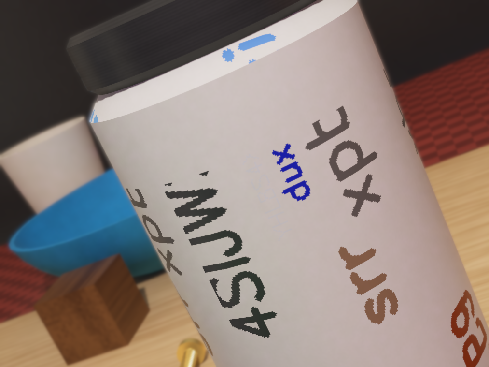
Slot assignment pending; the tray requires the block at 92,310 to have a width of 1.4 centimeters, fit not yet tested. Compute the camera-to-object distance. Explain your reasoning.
True size: about 4.7 cm
Endpoints: (49, 334), (137, 287)
Size in pixels = sqrt((137 - 49)^2 + (334 - 287)^2) = 100 px
Focal length: about 820 px
Depth = focal length * true size / size in pixels = 820 * 4.7 / 100 = 38.5 cm
